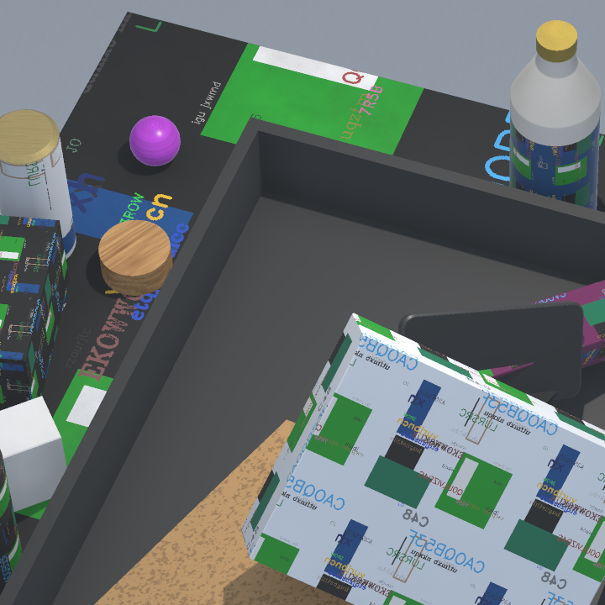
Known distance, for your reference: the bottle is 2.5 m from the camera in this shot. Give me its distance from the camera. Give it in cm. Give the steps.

Depth ≈ 250.0 cm (from the question)
No estimate is needed, so the answer is 250.0 cm.
